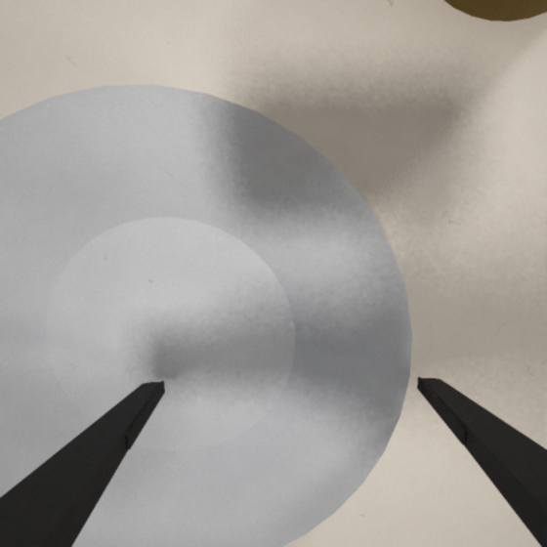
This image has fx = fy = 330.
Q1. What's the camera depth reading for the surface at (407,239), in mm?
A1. 112mm

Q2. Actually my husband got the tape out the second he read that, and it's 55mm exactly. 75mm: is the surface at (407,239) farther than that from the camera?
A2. no

